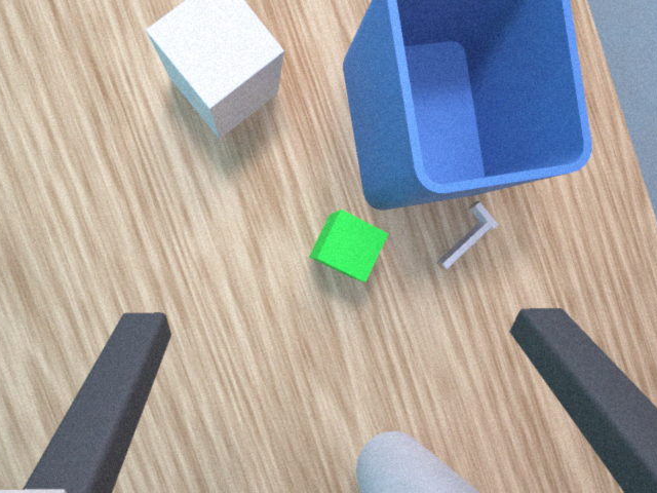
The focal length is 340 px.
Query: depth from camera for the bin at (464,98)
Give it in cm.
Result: 27.8 cm
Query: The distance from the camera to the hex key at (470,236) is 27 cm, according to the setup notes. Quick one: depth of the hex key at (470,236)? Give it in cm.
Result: 27 cm
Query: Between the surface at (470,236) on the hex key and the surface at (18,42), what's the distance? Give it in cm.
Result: 34.5 cm
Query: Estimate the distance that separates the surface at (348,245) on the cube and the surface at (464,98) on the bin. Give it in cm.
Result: 15.4 cm
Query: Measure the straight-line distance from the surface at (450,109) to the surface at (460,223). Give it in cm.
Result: 8.7 cm
